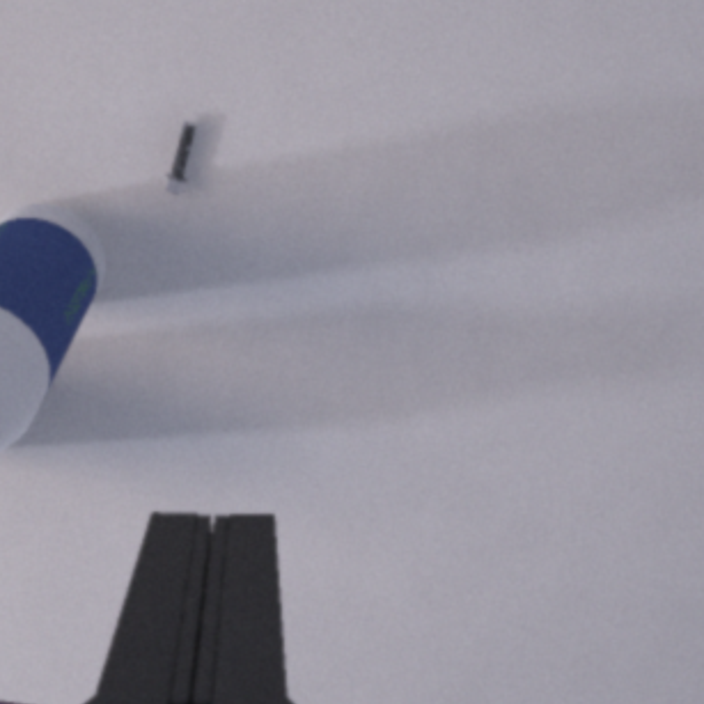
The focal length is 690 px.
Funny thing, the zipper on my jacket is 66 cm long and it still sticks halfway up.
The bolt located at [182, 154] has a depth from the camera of 23.8 cm.
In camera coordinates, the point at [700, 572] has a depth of 38.7 cm.
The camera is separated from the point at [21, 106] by 22.8 cm.
